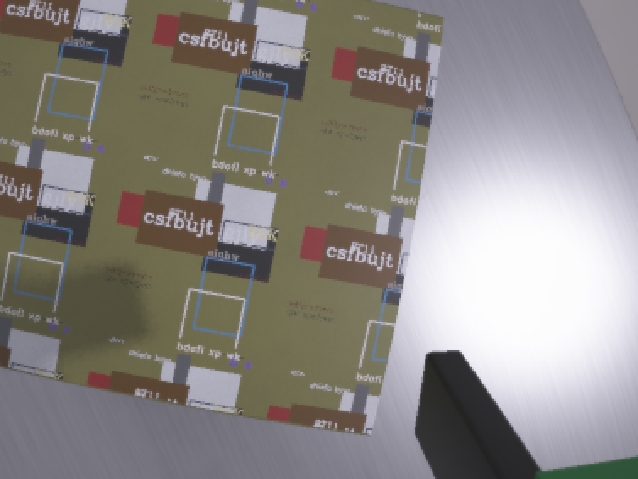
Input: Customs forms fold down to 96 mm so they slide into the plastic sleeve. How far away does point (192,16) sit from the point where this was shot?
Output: 201 mm.
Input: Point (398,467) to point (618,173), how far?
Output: 136 mm.
